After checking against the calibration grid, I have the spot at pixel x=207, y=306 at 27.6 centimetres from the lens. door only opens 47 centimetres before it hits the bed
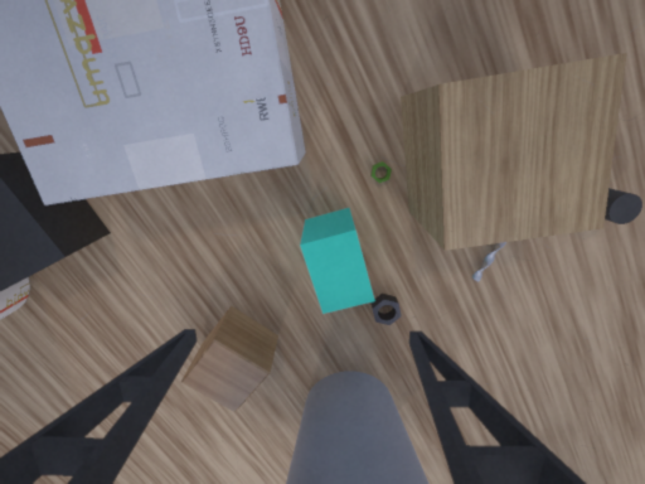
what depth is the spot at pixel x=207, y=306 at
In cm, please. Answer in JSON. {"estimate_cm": 27.6}
